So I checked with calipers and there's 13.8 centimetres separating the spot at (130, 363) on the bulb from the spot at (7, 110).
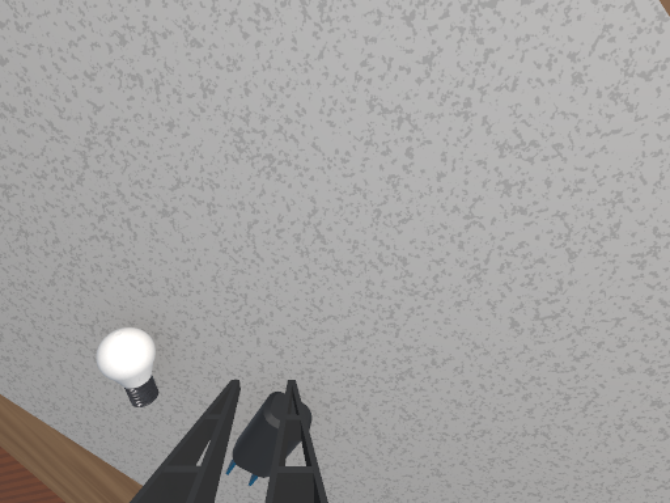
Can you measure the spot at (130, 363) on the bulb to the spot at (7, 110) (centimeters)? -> 13.8 centimetres
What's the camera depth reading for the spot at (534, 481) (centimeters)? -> 24.8 centimetres
